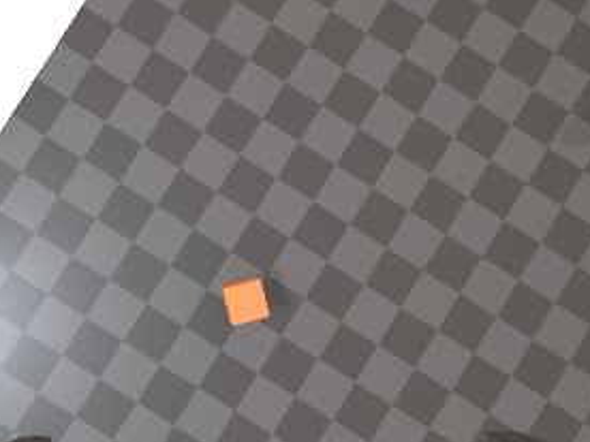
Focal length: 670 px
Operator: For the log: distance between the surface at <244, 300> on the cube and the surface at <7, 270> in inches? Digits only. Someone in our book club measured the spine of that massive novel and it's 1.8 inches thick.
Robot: 5.6
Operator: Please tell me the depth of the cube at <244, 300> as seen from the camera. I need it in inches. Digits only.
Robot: 15.1
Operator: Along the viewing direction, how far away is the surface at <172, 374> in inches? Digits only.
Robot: 15.7
